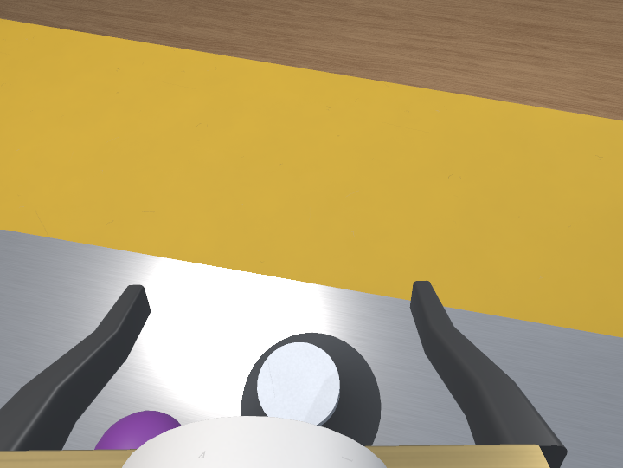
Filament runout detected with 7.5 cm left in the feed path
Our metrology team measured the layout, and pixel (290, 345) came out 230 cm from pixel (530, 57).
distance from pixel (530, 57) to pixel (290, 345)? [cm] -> 230
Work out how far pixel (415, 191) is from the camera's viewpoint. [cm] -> 50.9
